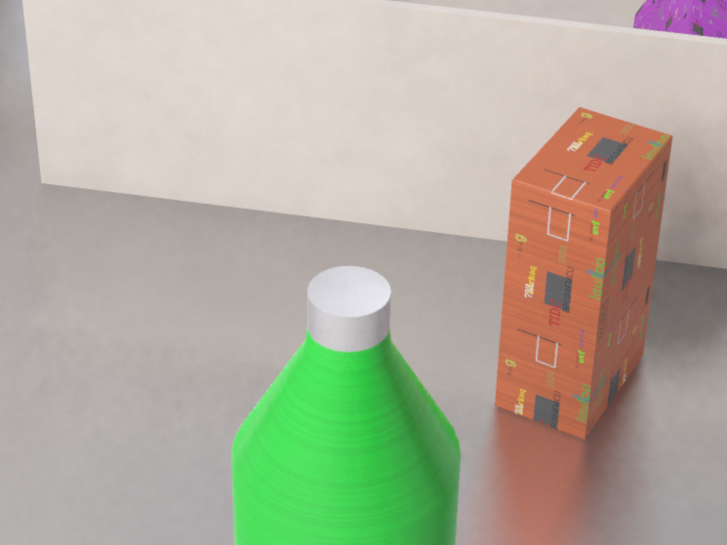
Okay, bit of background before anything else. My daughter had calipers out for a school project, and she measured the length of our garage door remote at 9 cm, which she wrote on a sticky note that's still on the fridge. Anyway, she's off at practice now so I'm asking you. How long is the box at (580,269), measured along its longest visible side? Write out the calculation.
Distance ≈ 102.6 cm
Endpoints: (555, 428), (598, 113)
Apparent size = √((598 - 555)² + (428 - 113)²) = 318 px
Focal length ≈ 1760 px
Actual size = distance · apparent size / focal length = 102.6 · 318 / 1760 = 18.5 cm
